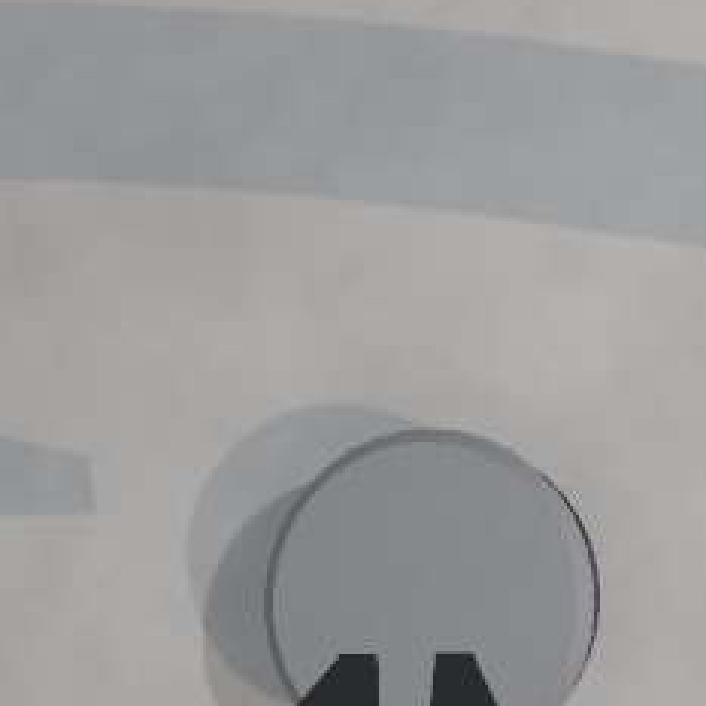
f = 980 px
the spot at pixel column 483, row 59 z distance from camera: 30.4 centimetres.
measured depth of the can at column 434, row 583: 24.2 centimetres.
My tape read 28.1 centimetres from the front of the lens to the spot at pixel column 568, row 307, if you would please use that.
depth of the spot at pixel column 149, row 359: 31.7 centimetres.
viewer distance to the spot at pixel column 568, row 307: 28.1 centimetres.
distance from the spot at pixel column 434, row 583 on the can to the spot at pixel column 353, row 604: 2.1 centimetres.
